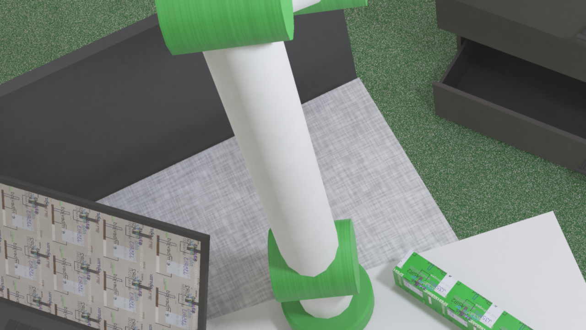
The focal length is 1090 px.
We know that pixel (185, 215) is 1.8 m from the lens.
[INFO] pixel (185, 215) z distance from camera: 1.8 m
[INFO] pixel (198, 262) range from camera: 1.56 m
